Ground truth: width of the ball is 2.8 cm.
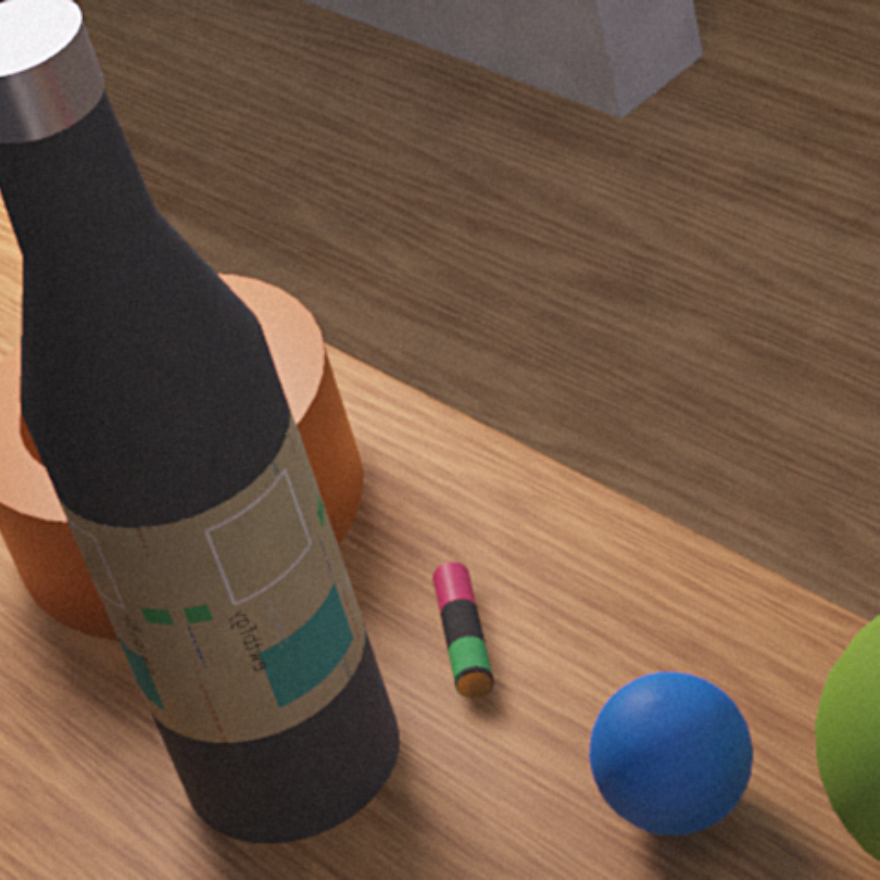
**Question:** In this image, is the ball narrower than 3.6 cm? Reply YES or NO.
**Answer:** YES

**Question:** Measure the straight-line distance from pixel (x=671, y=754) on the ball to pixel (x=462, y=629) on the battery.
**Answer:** 7.1 cm

